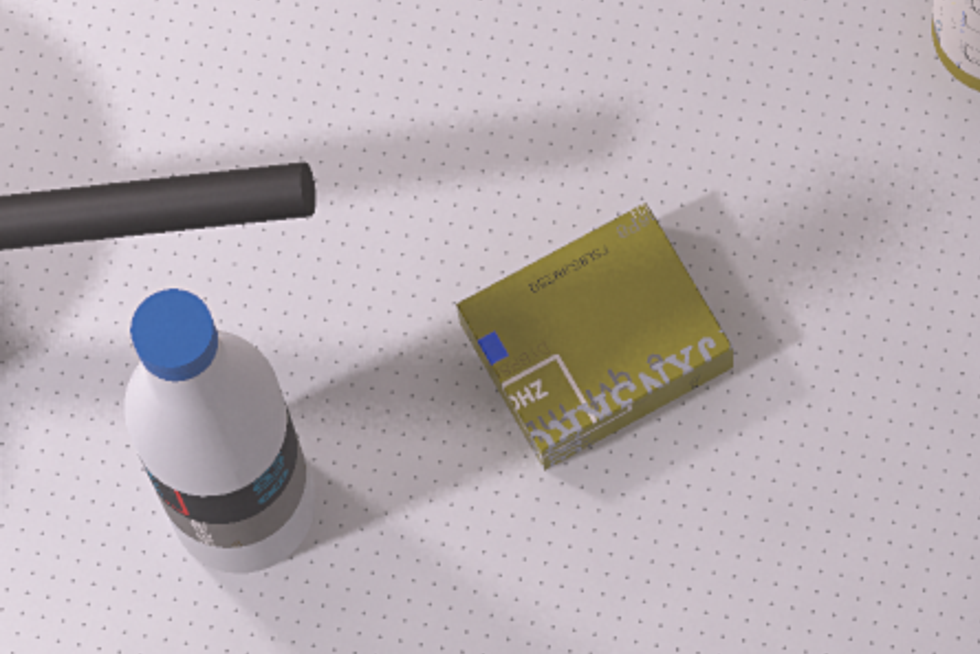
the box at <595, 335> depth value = 178 cm
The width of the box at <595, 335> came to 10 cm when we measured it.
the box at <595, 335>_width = 10 cm
